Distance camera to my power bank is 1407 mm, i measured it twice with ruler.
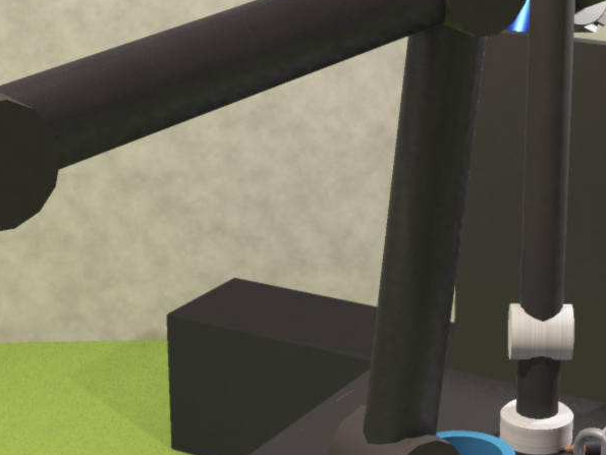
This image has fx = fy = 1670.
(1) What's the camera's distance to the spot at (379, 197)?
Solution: 4121 mm
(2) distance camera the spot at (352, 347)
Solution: 3336 mm
